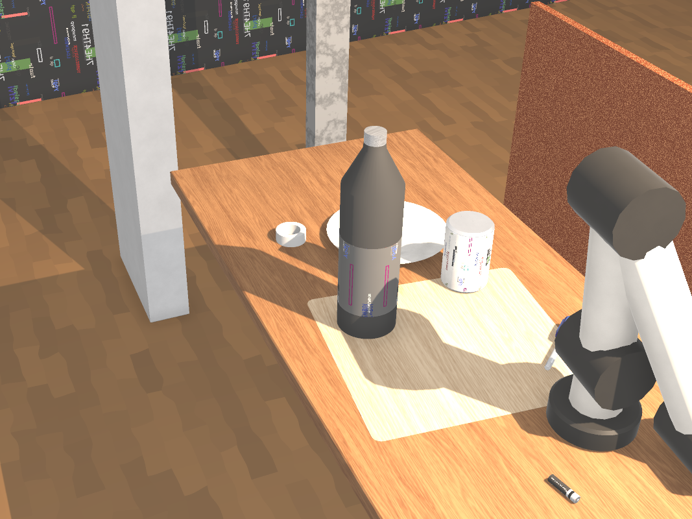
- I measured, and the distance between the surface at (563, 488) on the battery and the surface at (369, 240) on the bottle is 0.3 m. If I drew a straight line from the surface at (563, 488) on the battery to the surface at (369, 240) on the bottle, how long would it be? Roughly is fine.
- Based on your figure, 0.3 m.
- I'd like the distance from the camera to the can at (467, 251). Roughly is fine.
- The camera is 1.06 m from the can at (467, 251).
